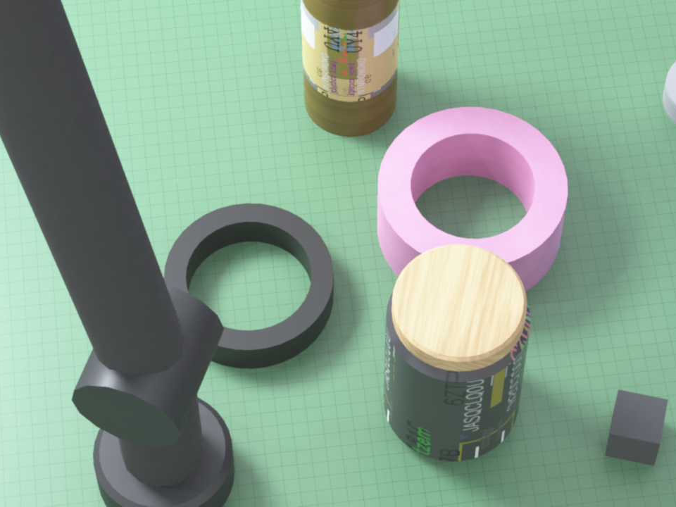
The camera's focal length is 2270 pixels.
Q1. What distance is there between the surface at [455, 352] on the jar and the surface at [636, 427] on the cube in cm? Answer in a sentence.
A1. They're about 14.6 centimetres apart.

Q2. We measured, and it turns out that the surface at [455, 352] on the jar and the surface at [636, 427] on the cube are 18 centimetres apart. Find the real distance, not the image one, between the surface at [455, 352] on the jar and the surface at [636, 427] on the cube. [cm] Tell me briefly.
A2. From what you told me, 18 centimetres.

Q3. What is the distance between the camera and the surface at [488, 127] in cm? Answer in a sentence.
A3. That's 171.7 centimetres.

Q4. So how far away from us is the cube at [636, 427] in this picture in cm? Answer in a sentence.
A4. The depth is 161.3 centimetres.

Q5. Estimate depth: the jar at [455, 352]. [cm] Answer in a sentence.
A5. The camera is 150.9 centimetres from the jar at [455, 352].

